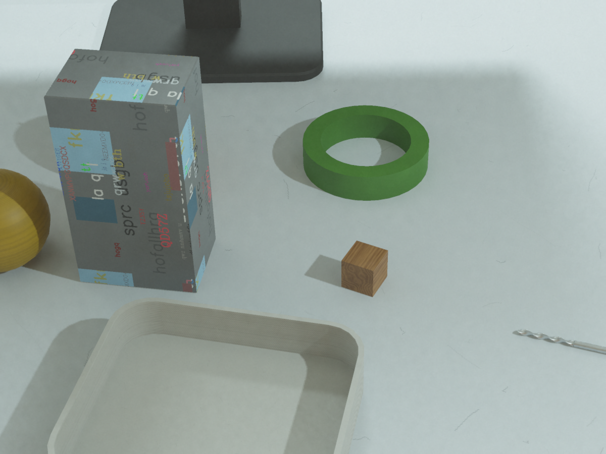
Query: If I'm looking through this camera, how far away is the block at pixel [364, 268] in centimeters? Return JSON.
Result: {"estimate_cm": 79.6}
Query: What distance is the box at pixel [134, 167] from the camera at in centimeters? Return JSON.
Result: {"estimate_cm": 75}
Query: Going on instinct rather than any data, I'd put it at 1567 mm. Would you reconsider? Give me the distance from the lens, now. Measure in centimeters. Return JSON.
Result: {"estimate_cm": 75}
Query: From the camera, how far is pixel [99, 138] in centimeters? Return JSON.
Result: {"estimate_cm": 74}
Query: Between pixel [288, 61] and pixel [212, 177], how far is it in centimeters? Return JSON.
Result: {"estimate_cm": 18.3}
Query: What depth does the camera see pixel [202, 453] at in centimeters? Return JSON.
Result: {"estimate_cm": 69.6}
